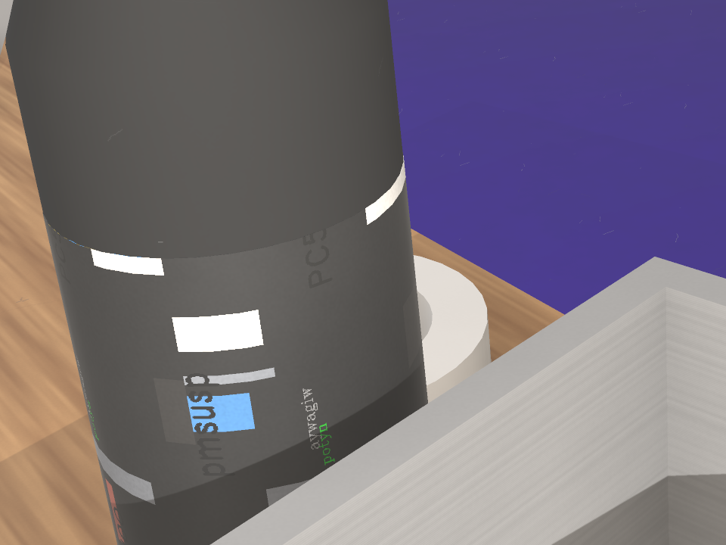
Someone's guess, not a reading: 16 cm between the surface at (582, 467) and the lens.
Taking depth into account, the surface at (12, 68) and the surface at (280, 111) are 5.6 cm apart.
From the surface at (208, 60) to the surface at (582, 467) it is 11.6 cm.
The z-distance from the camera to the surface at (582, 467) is 30.8 cm.
